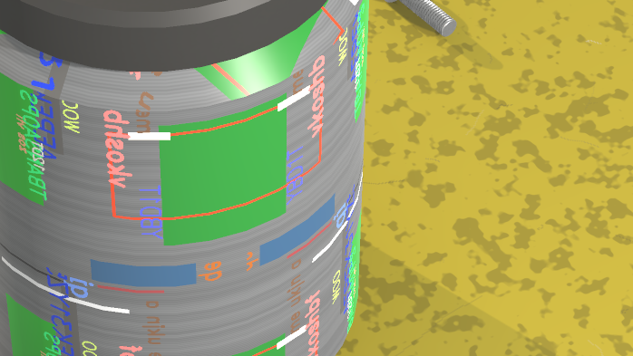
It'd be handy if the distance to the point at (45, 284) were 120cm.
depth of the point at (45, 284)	52.2cm
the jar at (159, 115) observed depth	47.9cm
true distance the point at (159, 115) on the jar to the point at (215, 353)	7.1cm
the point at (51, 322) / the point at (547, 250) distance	12.4cm
